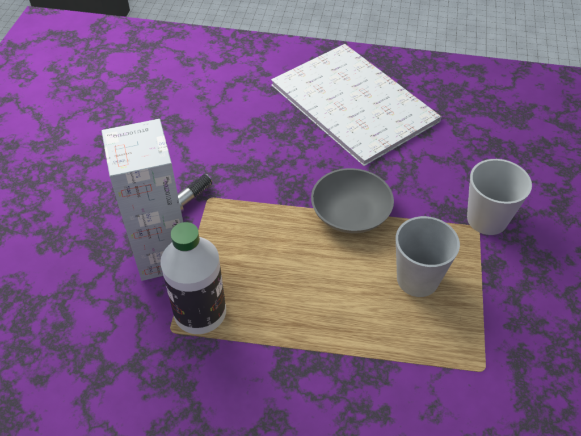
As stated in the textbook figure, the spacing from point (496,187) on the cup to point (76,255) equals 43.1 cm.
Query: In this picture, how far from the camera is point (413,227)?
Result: 63 cm
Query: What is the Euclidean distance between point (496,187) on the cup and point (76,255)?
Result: 43.1 cm
